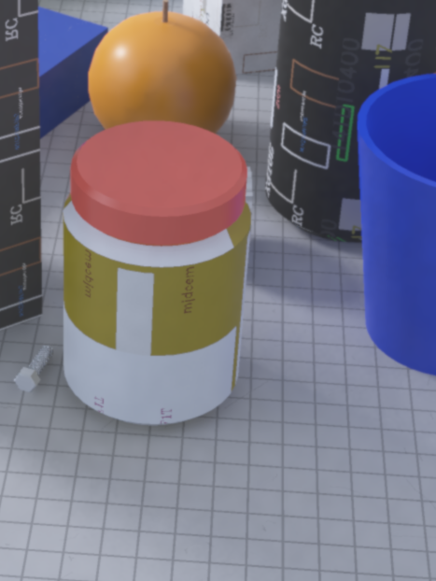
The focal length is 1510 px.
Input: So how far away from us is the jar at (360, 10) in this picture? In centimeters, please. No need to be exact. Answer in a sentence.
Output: The jar at (360, 10) has a depth from the camera of 58 centimeters.
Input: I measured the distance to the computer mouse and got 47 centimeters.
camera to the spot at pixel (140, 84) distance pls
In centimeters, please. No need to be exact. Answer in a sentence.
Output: Measured from the camera, the spot at pixel (140, 84) is 65 centimeters away.
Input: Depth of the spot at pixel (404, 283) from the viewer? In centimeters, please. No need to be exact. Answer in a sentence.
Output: The camera sees the spot at pixel (404, 283) at a depth of 55 centimeters.
